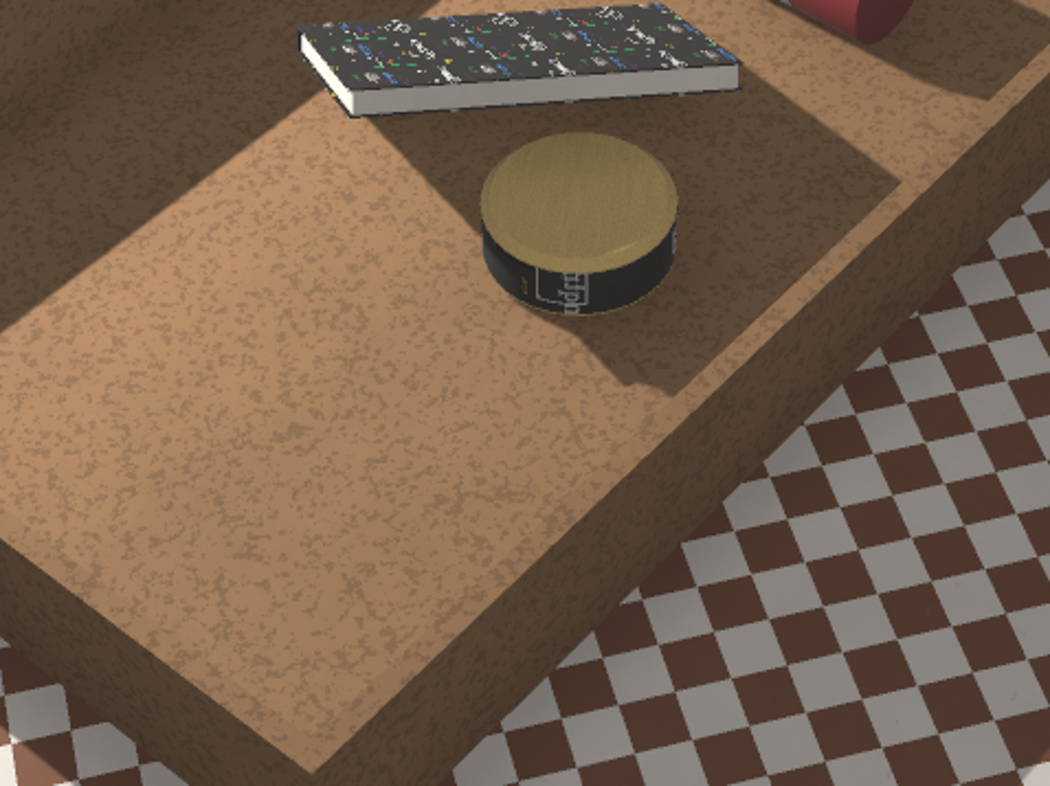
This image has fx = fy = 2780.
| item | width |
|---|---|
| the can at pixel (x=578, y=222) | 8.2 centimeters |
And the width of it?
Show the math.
True size = 8.2 cm (your figure)
So the width is 8.2 cm.
